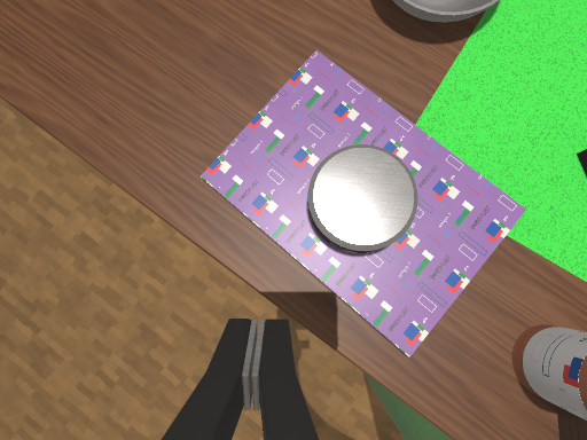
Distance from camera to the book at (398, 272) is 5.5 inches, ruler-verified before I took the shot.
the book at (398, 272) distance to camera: 5.5 inches
